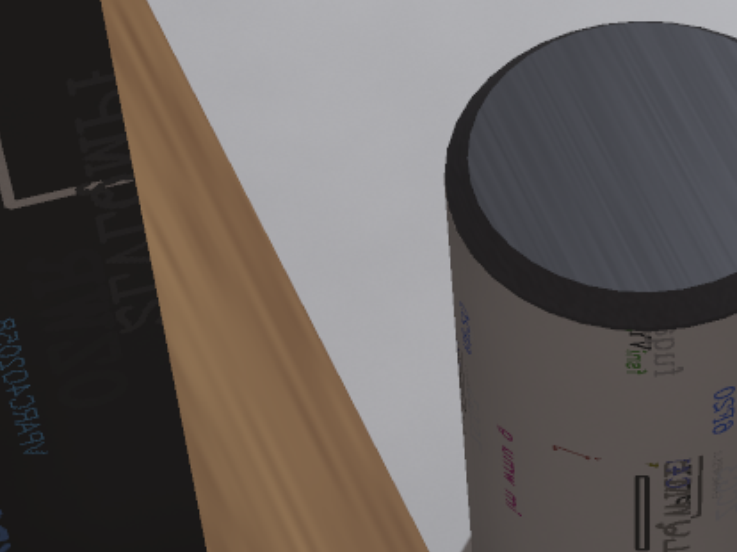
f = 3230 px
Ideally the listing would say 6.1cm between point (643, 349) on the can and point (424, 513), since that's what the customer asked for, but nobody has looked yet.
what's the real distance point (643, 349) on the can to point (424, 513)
About 12.8cm.
